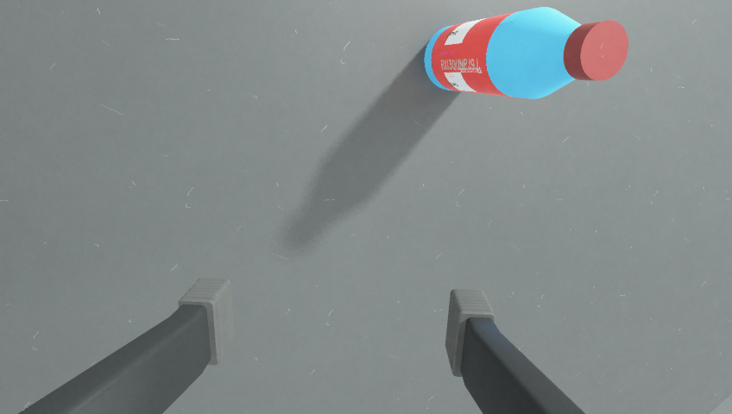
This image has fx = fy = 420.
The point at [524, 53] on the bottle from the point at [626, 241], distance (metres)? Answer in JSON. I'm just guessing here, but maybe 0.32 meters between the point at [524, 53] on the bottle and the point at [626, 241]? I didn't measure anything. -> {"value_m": 0.366}
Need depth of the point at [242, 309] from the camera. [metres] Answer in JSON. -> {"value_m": 0.404}
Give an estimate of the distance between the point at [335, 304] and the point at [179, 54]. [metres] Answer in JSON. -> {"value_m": 0.267}
